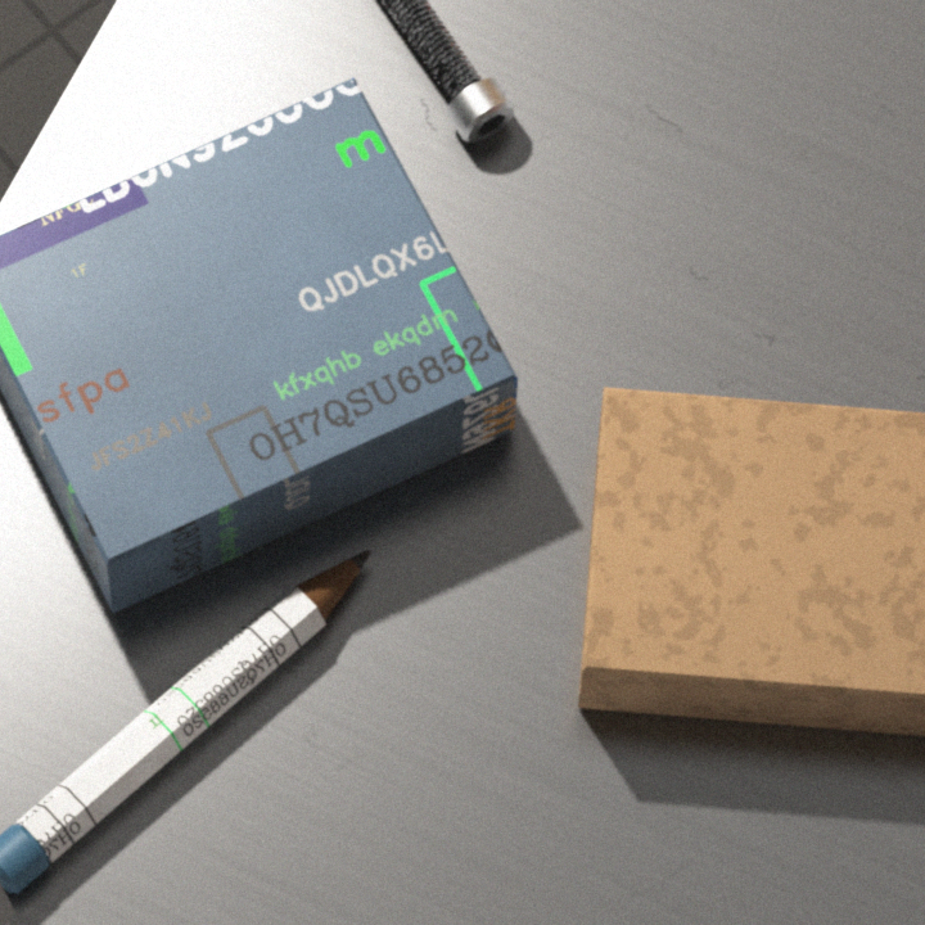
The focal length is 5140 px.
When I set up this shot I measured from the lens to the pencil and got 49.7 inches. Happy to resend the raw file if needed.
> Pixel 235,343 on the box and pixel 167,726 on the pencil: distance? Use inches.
3.8
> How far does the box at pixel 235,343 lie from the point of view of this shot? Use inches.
50.2
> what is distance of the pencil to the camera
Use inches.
49.7
